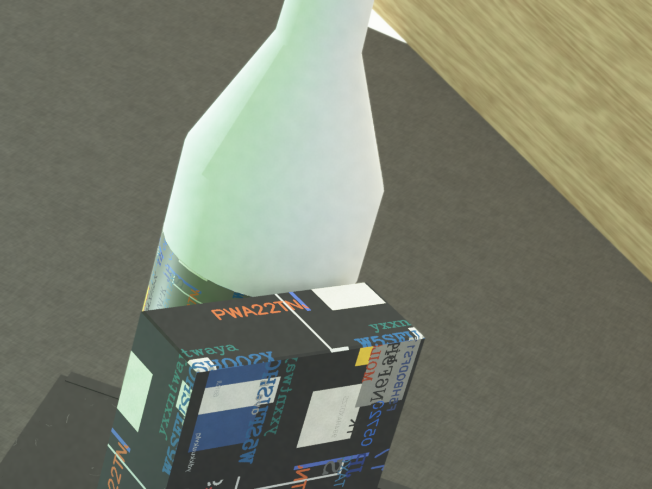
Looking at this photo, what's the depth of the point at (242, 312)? Close to 770 mm.
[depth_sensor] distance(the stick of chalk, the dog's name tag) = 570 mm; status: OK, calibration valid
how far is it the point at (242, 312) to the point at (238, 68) ~4396 mm
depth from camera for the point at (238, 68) Approximately 5141 mm.
